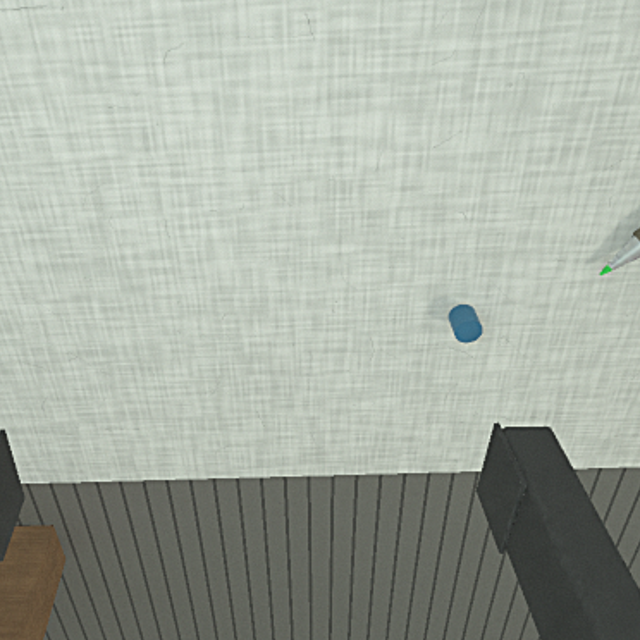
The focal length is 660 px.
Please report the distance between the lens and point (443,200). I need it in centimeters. 37.7
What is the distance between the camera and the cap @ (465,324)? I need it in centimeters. 40.8
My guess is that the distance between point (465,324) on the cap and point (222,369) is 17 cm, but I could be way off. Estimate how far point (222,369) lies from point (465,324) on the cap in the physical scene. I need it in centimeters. 15.9
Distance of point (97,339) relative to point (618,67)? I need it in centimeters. 33.3
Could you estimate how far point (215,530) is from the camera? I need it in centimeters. 157.1
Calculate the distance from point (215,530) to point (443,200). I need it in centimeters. 136.1
